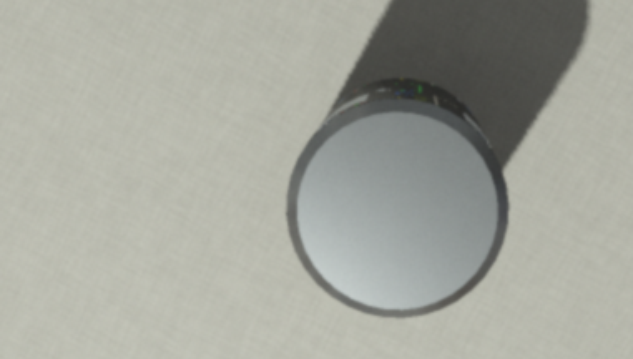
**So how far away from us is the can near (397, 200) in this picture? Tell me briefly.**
39.9 centimetres from the camera.

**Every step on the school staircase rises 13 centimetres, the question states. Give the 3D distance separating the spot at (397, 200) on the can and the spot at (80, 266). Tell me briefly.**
That's roughly 18 centimetres.

